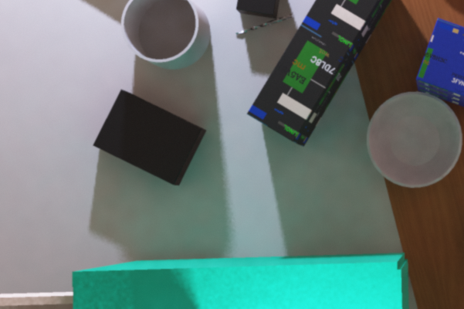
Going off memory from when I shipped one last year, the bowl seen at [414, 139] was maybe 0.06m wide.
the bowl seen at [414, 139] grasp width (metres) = 0.11
